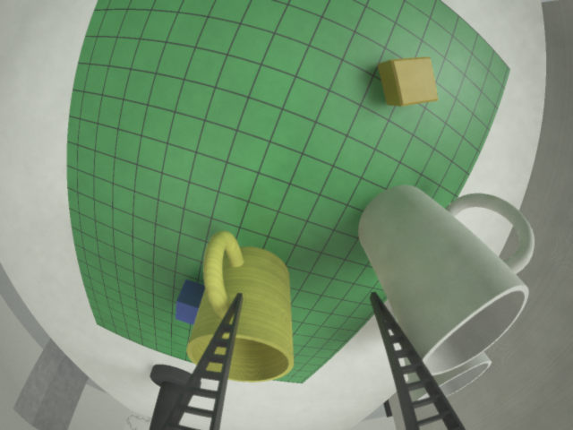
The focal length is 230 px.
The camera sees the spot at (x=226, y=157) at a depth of 14.9cm.
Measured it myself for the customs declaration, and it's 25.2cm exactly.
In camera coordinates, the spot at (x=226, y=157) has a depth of 25.2cm.
